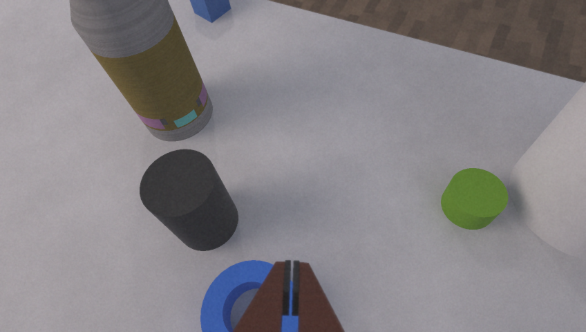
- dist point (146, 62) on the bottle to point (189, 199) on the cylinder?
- 9.5 centimeters.
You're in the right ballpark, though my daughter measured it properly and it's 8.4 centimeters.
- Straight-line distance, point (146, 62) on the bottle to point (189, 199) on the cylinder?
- 8.4 centimeters.
